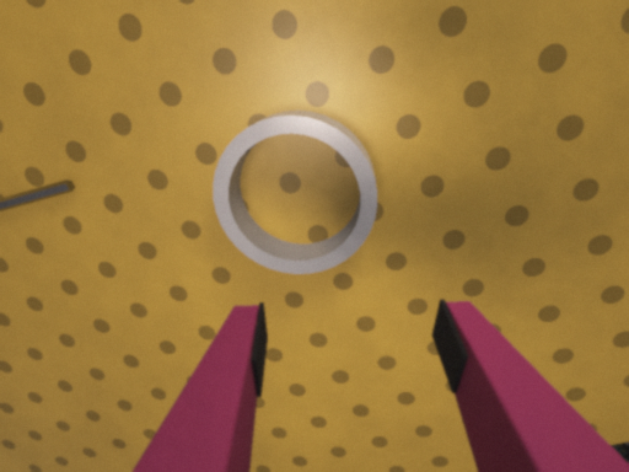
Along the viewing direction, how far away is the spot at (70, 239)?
The depth of the spot at (70, 239) is 273 mm.
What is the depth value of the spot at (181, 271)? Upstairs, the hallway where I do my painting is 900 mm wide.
The depth at the spot at (181, 271) is 274 mm.
